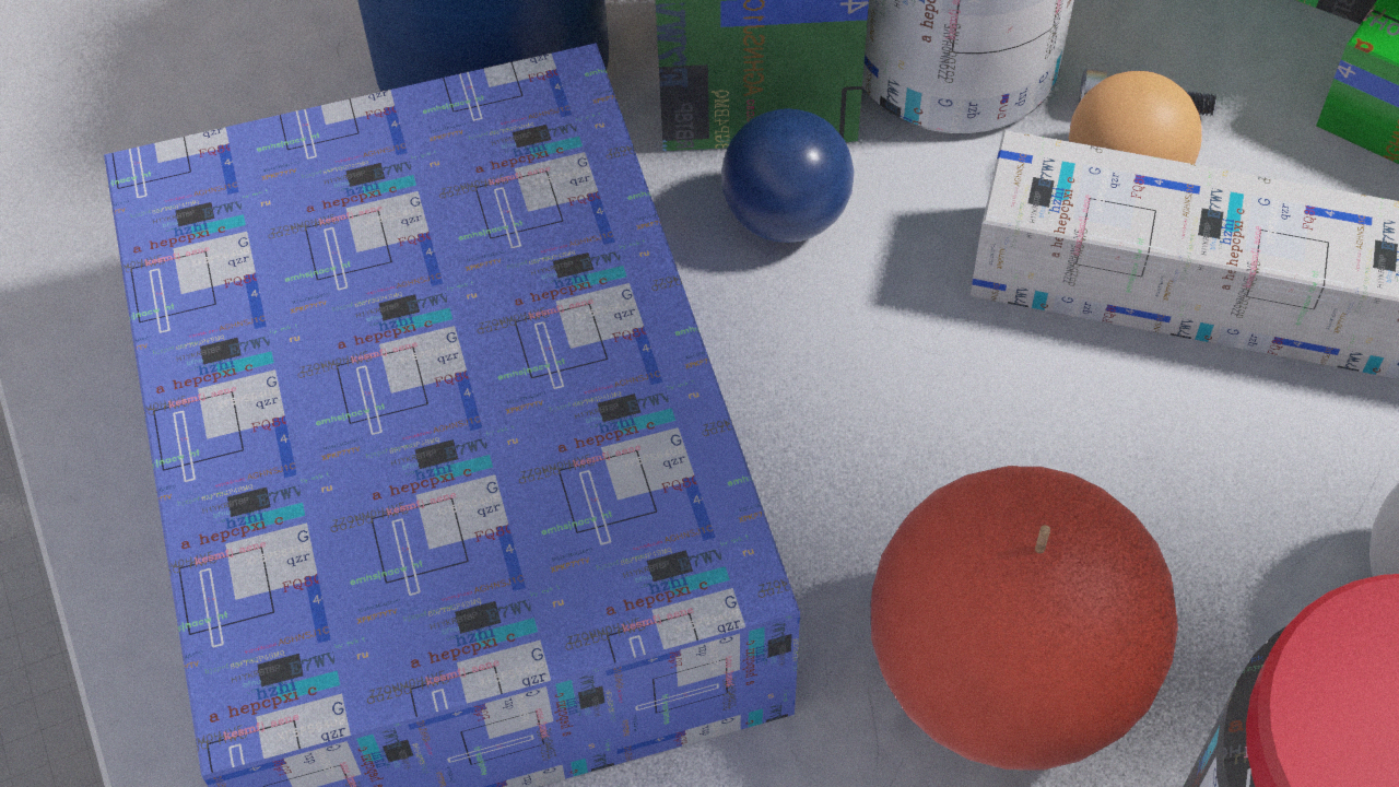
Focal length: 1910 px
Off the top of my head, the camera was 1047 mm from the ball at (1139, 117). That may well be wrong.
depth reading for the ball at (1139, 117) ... 610 mm.
